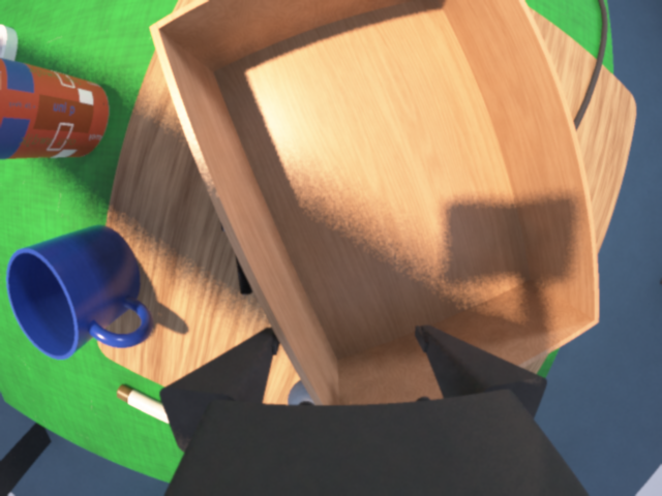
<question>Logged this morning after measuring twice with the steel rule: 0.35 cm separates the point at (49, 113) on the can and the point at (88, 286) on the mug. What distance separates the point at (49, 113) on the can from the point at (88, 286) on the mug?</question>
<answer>About 11.9 cm, going by the photo. Is 0.35 cm a typo?</answer>
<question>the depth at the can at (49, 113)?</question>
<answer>13.4 cm</answer>
